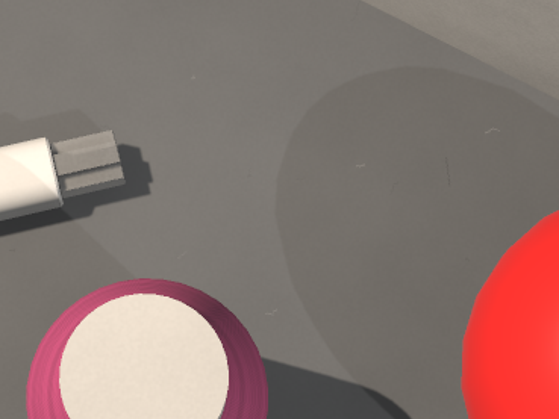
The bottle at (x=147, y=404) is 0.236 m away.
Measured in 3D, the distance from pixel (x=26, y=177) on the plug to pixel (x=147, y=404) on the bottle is 0.078 m.
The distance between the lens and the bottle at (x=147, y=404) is 0.236 m.
